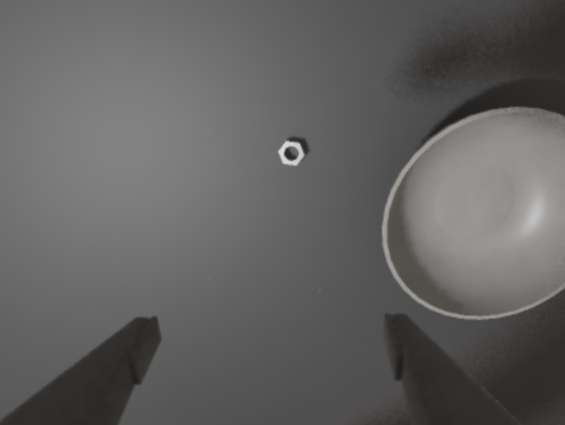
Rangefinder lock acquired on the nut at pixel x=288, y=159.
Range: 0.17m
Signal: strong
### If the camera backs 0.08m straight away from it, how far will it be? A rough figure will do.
0.25m

